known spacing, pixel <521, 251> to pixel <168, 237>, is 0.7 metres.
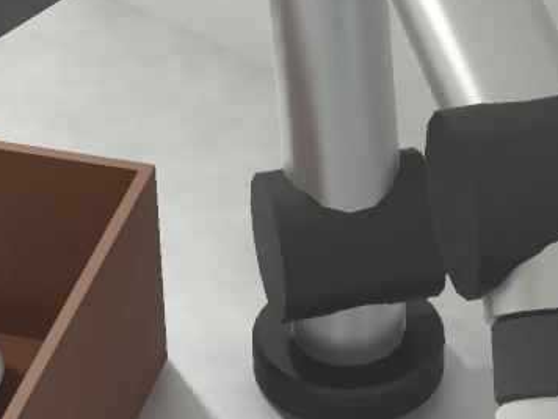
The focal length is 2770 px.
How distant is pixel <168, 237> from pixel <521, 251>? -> 0.7 metres.
